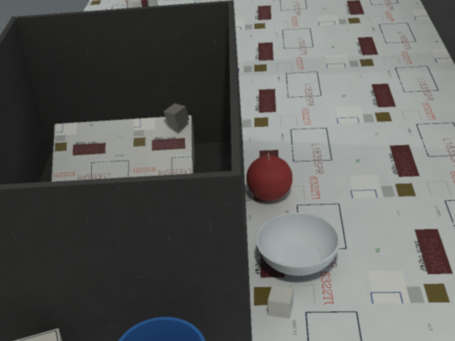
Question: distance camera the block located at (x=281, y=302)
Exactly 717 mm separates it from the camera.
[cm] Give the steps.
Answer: Distance from the camera = 71.7 cm (your figure)
So the depth is 71.7 cm.
